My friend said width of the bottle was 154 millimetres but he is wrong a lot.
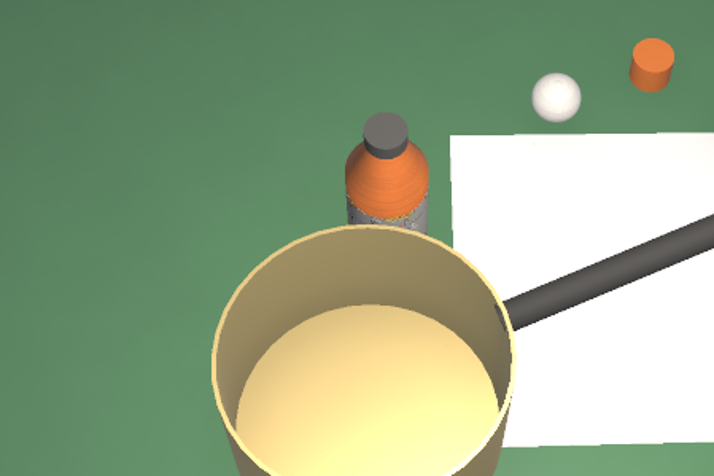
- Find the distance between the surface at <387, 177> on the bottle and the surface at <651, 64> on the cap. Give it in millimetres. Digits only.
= 293
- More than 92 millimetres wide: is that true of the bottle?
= No
